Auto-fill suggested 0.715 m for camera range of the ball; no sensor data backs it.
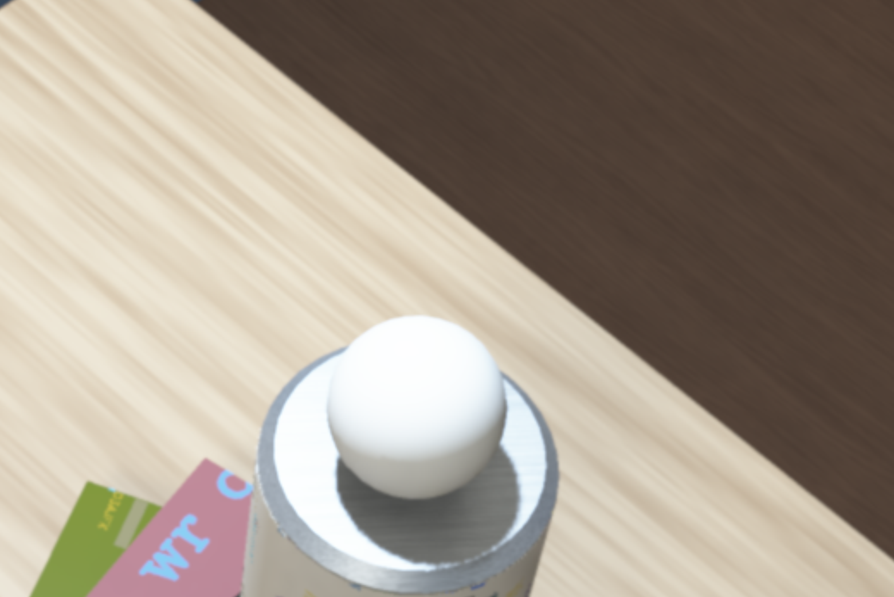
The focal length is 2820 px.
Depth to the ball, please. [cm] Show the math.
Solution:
Real size ≈ 4.2 cm
Edges: (335, 448), (498, 366)
Apparent size = √((498 − 335)² + (448 − 366)²) = 182 px
Depth = focal length × real size ÷ apparent size = 2820 × 4.2 ÷ 182 = 65.1 cm
